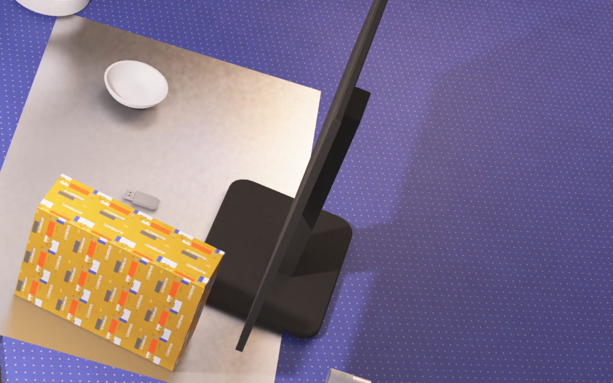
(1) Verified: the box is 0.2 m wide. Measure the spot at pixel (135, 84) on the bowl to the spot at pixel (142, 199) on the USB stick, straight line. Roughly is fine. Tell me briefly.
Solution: It comes to 0.2 m.
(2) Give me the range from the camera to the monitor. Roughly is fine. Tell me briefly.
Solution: It's 2 m away.
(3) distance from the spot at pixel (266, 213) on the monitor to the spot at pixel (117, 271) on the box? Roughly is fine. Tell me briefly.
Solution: It comes to 0.3 m.
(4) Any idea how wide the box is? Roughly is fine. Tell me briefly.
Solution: 0.2 m
